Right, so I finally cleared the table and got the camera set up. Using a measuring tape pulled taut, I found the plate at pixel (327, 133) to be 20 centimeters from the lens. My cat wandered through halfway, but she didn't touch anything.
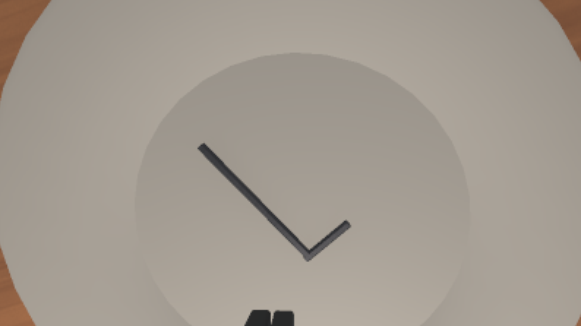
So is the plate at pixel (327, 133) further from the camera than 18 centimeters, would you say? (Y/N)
Y
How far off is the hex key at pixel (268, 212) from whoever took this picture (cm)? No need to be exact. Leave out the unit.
21
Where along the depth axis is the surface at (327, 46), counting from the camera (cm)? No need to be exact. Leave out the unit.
19
